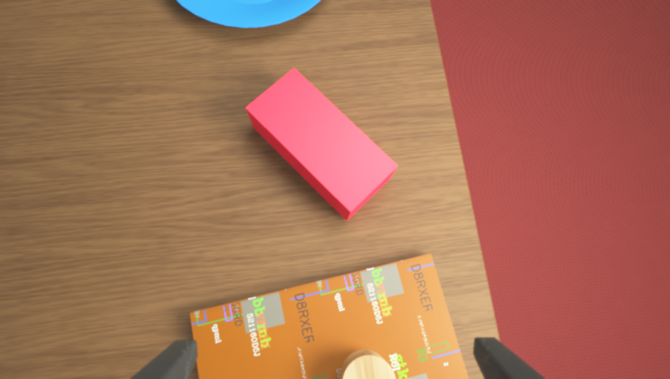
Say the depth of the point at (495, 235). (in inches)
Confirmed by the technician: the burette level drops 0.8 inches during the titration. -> 42 inches
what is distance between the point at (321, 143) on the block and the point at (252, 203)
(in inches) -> 3.3 inches
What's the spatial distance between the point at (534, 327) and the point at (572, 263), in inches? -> 8.5 inches
